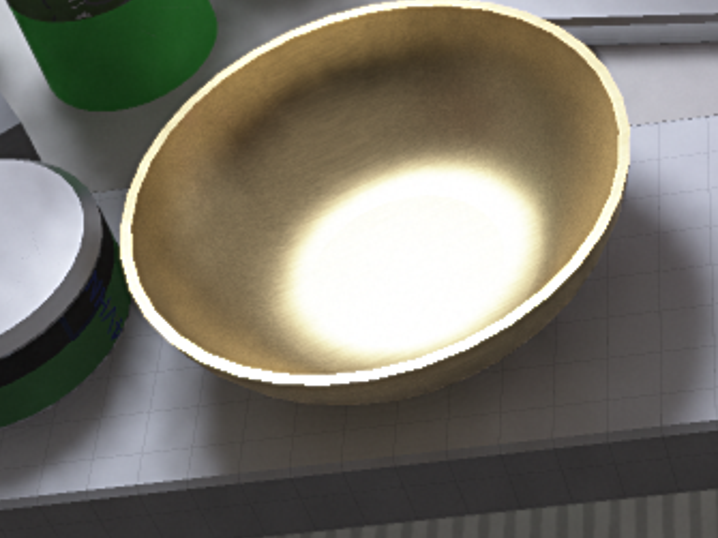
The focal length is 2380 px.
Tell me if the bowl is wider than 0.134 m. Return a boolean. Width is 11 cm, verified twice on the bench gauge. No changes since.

false

